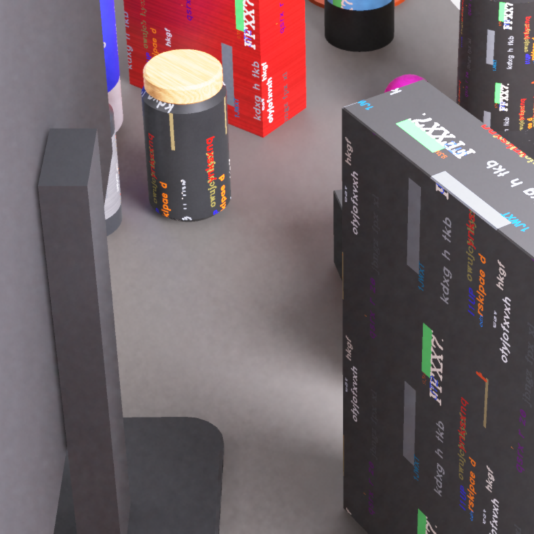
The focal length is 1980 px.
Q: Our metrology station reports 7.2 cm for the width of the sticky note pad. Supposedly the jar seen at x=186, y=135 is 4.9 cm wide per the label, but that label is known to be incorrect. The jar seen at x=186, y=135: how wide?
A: Roughly 6 cm.
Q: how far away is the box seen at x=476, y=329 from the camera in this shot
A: Roughly 101.5 cm.
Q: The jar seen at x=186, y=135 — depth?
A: Roughly 142 cm.
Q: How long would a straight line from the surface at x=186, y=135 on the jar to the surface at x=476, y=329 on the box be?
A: Roughly 46.9 cm.
